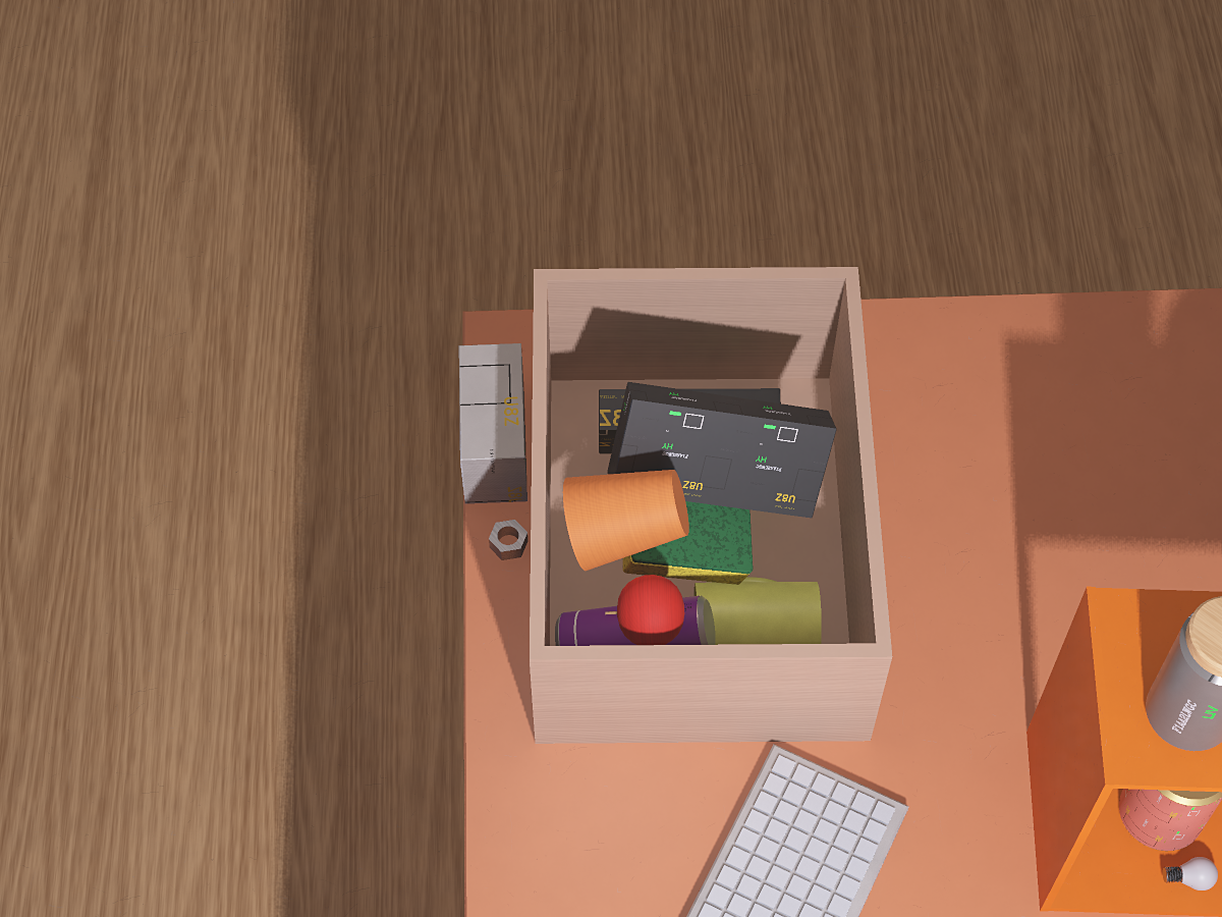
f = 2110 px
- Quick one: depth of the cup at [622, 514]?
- I'd estimate 1.78 m.
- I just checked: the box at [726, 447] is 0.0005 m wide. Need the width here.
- It looks closer to 0.1 m, so I'd double-check that 0.0005 m.
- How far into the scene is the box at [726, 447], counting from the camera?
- Somewhere near 1.84 m.
